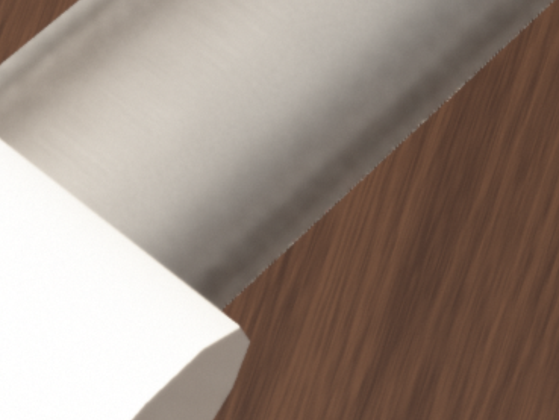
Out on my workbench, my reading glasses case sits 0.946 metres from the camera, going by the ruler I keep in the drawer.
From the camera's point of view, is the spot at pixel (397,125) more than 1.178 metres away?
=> no
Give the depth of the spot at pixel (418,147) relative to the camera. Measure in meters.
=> 1.642
